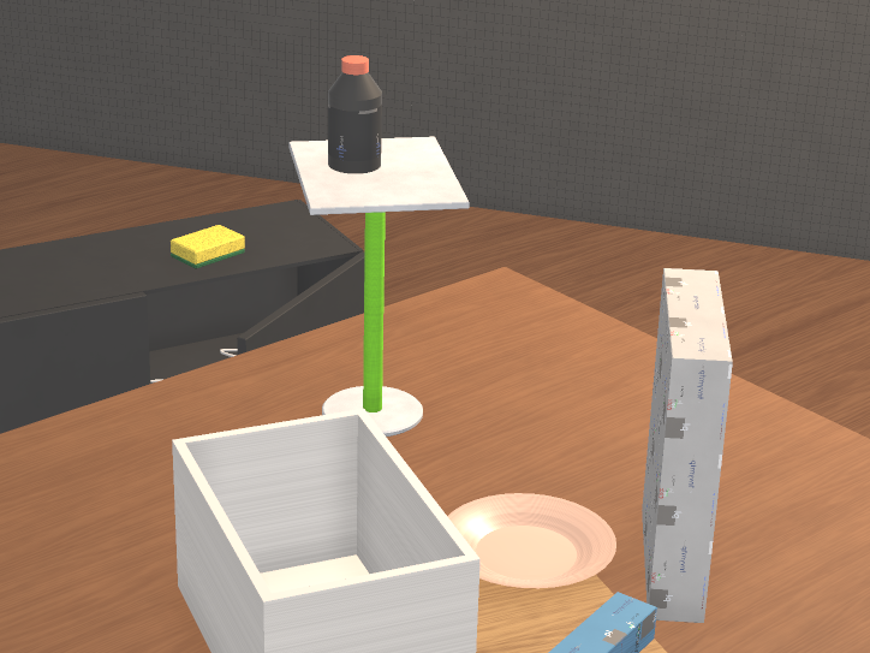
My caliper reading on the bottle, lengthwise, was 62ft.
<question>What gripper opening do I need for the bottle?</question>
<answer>0.2ft</answer>
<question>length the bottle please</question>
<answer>That 62ft doesn't fit this picture. I'd estimate 0.4ft.</answer>
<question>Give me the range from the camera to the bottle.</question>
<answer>6.8ft</answer>
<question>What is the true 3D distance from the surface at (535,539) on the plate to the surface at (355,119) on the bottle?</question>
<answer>1.7ft</answer>
